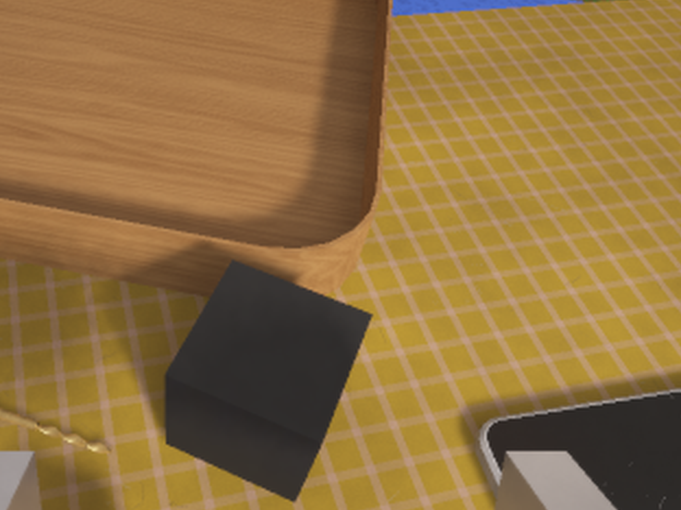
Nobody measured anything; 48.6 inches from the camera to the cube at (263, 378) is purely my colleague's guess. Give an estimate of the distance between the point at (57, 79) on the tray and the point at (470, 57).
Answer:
9.3 inches
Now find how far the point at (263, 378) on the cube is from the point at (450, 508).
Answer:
3.4 inches
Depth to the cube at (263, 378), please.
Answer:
7.3 inches
